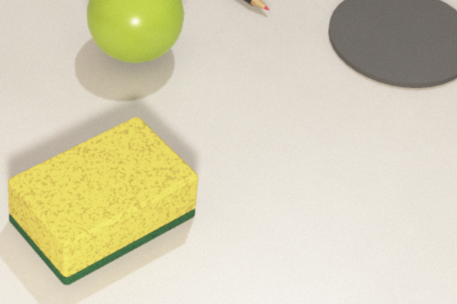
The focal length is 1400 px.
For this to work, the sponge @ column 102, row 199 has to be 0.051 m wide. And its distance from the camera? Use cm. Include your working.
Actual size ≈ 6.4 cm
Endpoints: (75, 146), (131, 249)
Apparent size = sqrt((131 - 75)^2 + (249 - 146)^2) = 117 px
Depth = focal length * actual size / apparent size = 1400 * 6.4 / 117 = 76.6 cm
